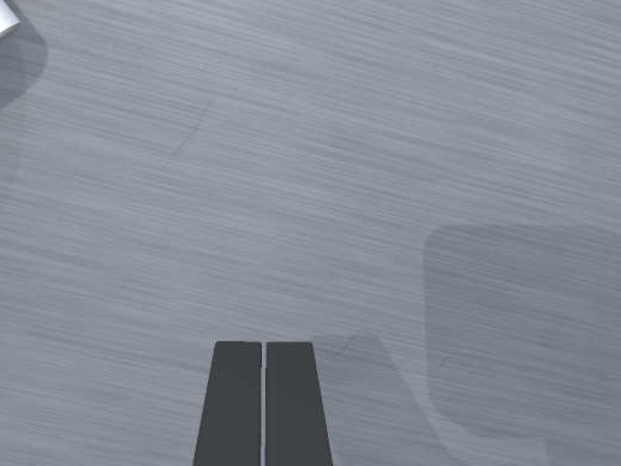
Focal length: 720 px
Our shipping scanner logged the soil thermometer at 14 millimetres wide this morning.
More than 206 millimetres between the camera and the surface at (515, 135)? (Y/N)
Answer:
N
